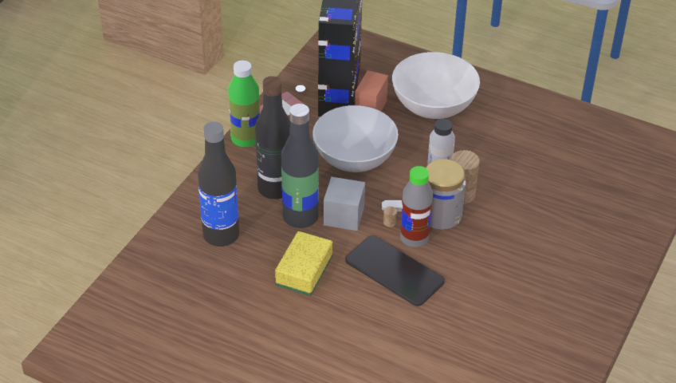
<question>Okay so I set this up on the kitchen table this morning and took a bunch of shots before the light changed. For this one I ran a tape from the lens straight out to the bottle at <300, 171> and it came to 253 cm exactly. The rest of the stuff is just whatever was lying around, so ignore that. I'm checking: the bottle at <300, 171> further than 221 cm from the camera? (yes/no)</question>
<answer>yes</answer>
